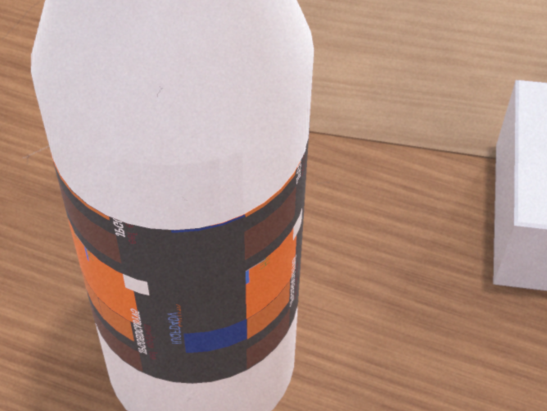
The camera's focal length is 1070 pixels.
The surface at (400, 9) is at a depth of 0.427 metres.
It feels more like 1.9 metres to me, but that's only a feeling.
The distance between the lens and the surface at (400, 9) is 0.427 metres.
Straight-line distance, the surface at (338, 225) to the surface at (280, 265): 0.109 metres.
